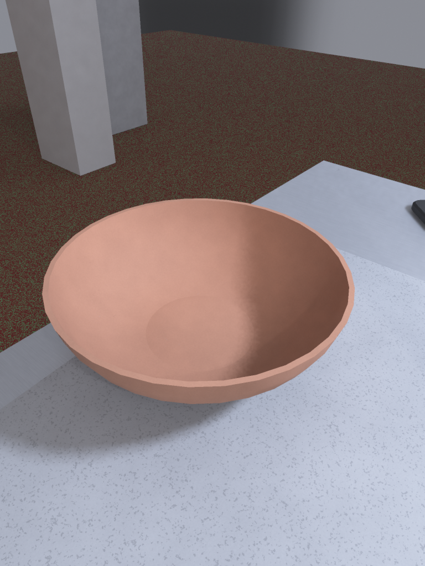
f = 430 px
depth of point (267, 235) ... 30.7 centimeters
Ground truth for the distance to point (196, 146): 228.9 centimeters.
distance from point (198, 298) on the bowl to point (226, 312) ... 2.4 centimeters
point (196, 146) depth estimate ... 228.9 centimeters
